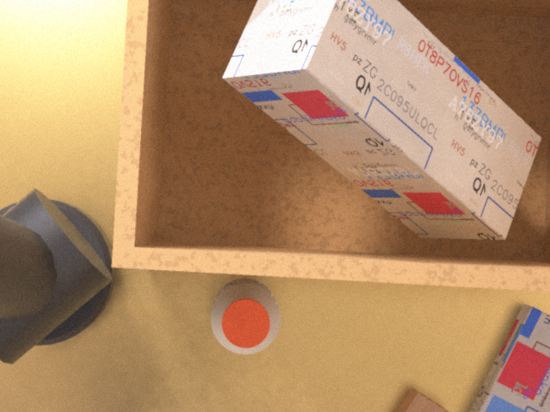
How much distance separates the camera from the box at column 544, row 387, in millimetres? 922 mm
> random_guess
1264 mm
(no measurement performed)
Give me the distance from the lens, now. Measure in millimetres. 922 mm
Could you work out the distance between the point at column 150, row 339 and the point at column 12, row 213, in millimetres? 166 mm
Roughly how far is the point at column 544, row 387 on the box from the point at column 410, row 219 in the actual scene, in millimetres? 181 mm
